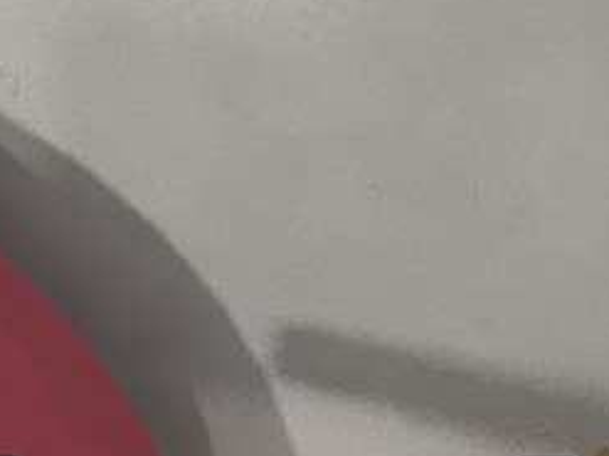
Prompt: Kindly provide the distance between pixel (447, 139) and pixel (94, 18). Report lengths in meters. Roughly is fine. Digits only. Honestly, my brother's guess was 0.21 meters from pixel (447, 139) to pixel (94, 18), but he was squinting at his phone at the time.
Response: 0.06

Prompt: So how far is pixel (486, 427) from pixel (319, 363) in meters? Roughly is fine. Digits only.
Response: 0.03

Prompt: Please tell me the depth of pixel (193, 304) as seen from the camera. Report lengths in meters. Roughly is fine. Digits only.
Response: 0.16

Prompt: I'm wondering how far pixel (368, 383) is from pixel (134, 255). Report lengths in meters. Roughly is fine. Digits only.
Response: 0.05

